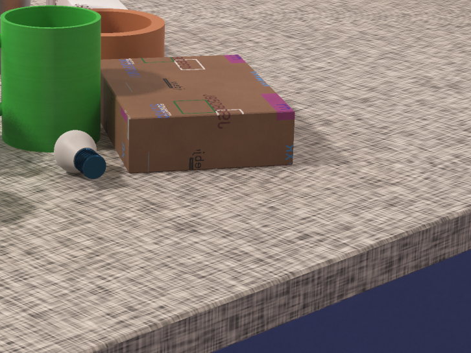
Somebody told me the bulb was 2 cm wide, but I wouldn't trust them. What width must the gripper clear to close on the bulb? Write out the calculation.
Depth ≈ 101.1 cm
Endpoints: (75, 173), (87, 134)
Apparent span = √((87 - 75)² + (173 - 134)²) = 41 px
Focal length ≈ 1520 px
True span = depth × apparent span / focal length = 101.1 × 41 / 1520 = 2.7 cm
